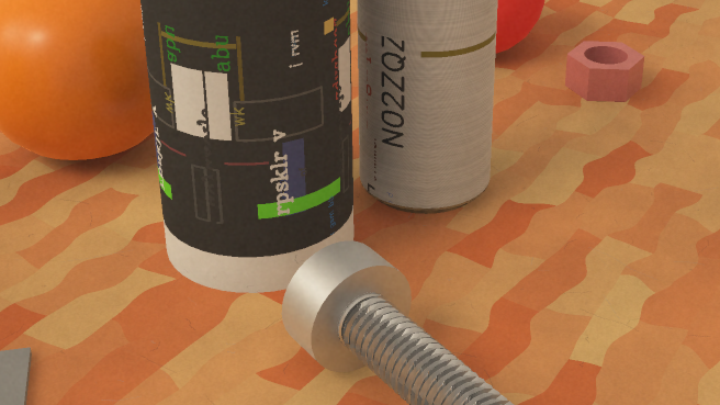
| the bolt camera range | 36 cm. |
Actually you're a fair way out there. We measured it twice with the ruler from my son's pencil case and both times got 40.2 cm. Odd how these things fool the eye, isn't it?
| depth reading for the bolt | 40.2 cm. |
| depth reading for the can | 47.7 cm. |
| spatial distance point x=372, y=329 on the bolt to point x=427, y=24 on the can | 13.3 cm. |
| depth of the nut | 62 cm. |
